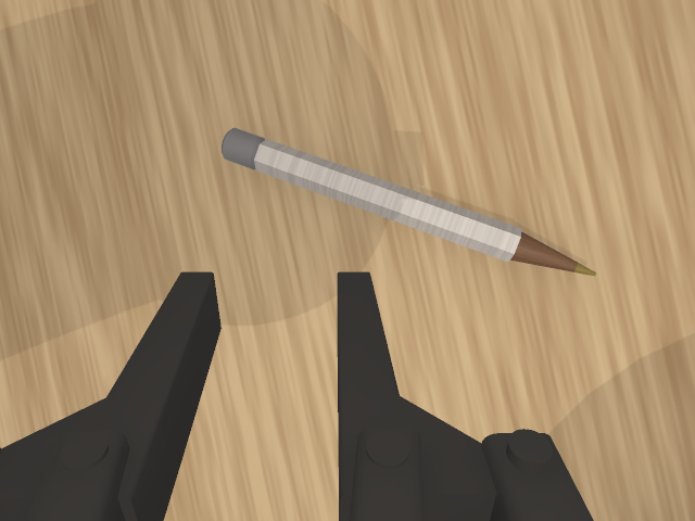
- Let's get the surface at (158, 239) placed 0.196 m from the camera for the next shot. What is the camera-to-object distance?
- 0.171 m.
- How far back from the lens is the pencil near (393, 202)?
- 0.149 m.
